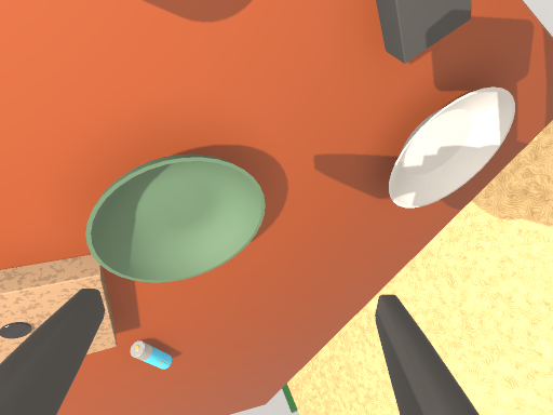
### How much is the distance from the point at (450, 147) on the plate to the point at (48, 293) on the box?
40.4 centimeters

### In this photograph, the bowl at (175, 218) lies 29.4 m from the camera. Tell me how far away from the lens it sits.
It looks closer to 29.4 centimeters, so I'd double-check that 29.4 m.

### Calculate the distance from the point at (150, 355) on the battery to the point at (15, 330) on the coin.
16.5 centimeters

